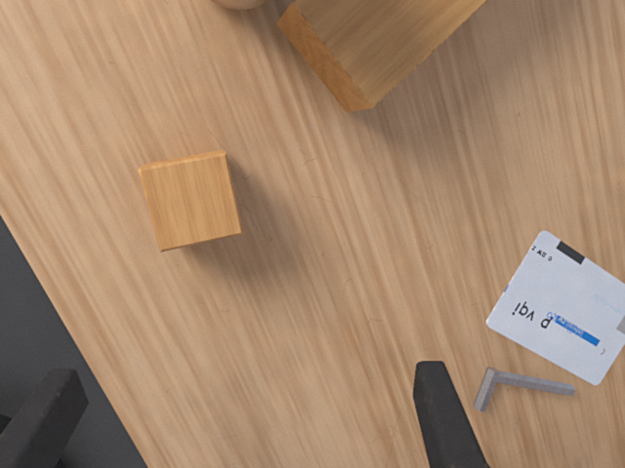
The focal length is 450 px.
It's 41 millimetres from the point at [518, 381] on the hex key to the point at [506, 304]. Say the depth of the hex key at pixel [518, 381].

Depth: 228 millimetres.

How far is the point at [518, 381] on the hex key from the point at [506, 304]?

Straight line: 41 millimetres.

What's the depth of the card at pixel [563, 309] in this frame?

That's 232 millimetres.

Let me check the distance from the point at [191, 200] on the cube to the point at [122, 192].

It comes to 38 millimetres.

